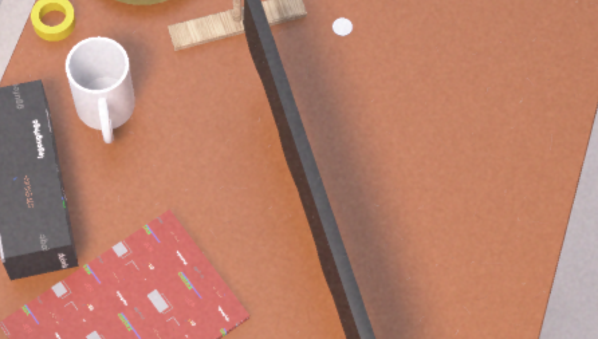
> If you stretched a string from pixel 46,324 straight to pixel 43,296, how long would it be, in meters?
0.03 m
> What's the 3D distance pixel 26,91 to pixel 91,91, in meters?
0.08 m
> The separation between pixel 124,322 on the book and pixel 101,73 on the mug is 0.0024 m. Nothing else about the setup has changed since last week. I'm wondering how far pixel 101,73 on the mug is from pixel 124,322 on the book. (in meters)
It looks closer to 0.3 m, so I'd double-check that 0.0024 m.
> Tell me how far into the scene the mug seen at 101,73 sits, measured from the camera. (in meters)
1.72 m
